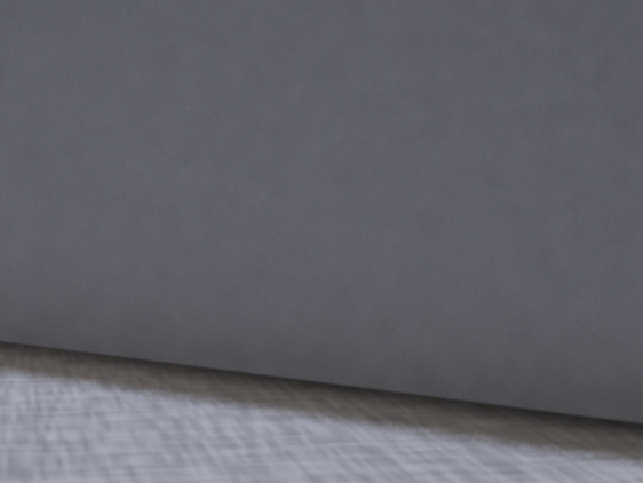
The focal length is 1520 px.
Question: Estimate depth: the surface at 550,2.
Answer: Roughly 0.28 meters from the viewpoint.

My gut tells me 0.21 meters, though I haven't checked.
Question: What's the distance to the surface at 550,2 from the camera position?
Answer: 0.28 meters, roughly.

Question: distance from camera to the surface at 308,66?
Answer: Its depth is about 0.31 meters.

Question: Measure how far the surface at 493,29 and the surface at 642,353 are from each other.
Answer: My estimate is 0.07 meters.

